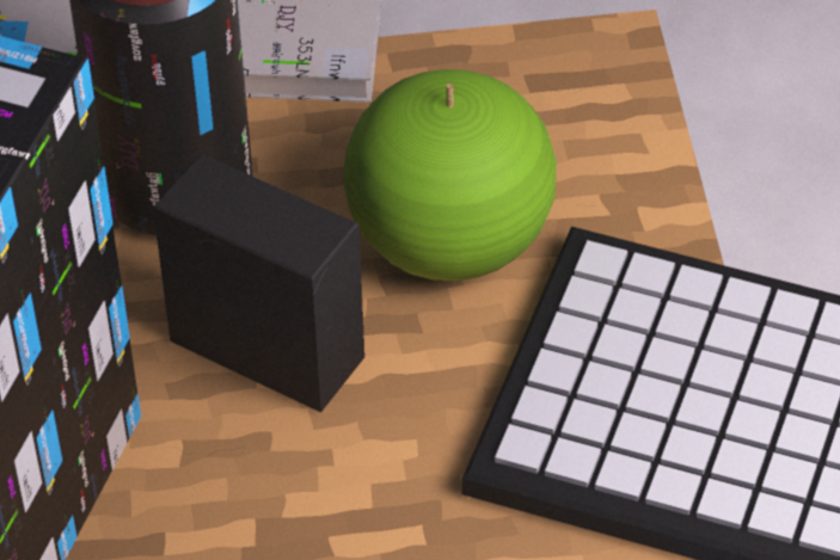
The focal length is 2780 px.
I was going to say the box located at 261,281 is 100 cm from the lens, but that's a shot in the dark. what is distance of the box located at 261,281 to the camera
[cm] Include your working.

Physical size: about 8.5 cm
Edge pixels: (155, 231), (362, 329)
Size in pixels = sqrt((362 - 155)^2 + (329 - 231)^2) = 229 px
Distance from the camera = focal length * physical size / size in pixels = 2780 * 8.5 / 229 = 103.2 cm
